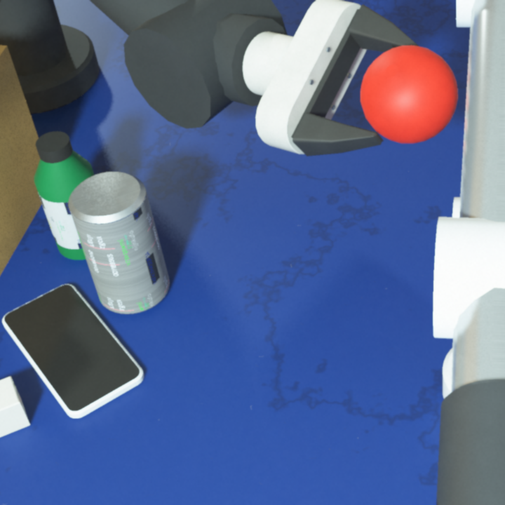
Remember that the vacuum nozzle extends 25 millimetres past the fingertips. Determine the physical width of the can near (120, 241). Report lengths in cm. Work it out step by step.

Depth ≈ 92.4 cm
Edge pixels: (85, 254), (155, 231)
Span in pixels = sqrt((155 - 85)^2 + (254 - 231)^2) = 74 px
Focal length ≈ 1060 px
Physical span = depth * span in pixels / focal length = 92.4 * 74 / 1060 = 6.5 cm
